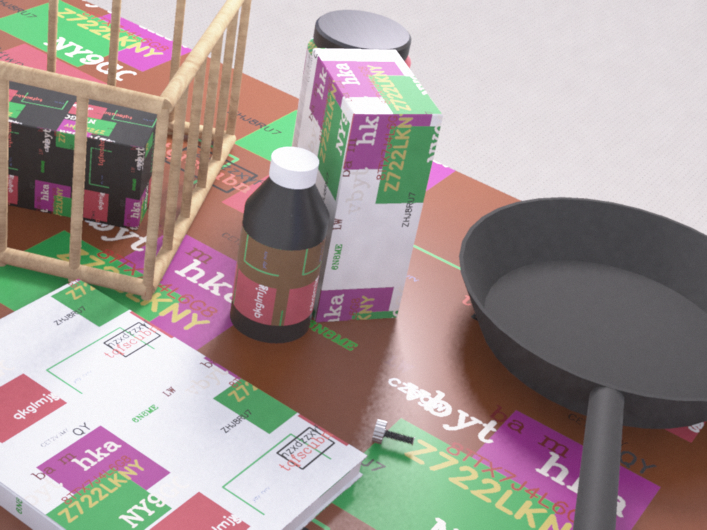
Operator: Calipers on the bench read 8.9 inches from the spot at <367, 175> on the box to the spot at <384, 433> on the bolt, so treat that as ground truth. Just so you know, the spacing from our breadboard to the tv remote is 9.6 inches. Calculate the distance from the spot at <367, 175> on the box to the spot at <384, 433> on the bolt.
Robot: Straight line: 8.9 inches.
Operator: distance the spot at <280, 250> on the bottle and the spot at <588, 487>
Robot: Straight line: 13.4 inches.
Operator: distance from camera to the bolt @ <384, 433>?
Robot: That's 41.5 inches.
